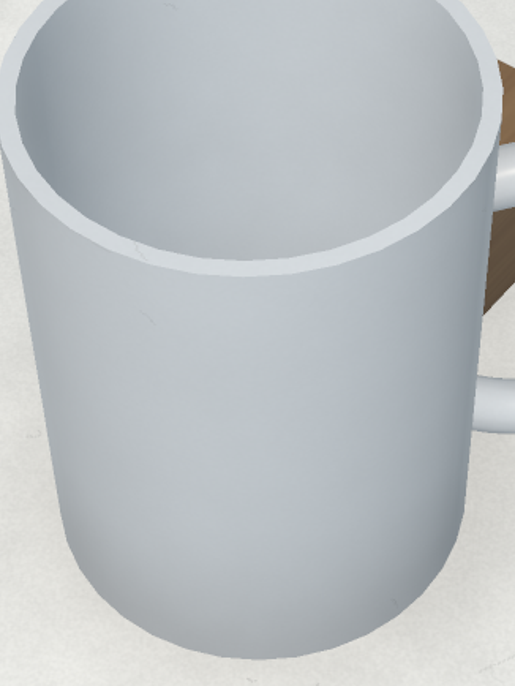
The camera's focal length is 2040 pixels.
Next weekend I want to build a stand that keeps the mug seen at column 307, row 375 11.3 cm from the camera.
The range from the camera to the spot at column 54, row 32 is 32.2 cm.
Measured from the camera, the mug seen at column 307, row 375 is 30.2 cm away.
